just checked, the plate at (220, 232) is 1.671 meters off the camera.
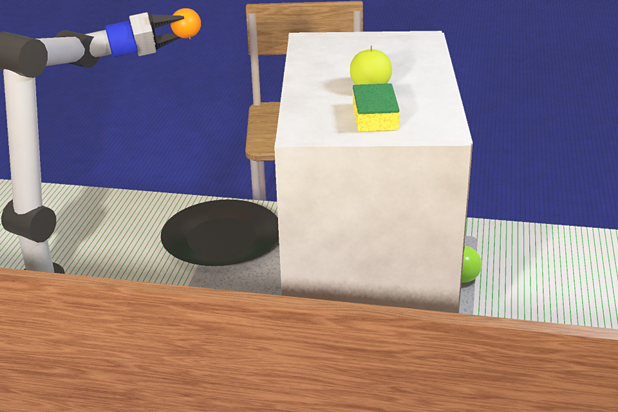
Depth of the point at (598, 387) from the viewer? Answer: That's 0.934 meters.
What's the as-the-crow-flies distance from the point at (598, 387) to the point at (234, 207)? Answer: 0.925 meters
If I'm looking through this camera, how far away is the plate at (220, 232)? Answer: The camera is 1.671 meters from the plate at (220, 232).
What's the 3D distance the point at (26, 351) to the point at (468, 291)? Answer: It comes to 0.742 meters.
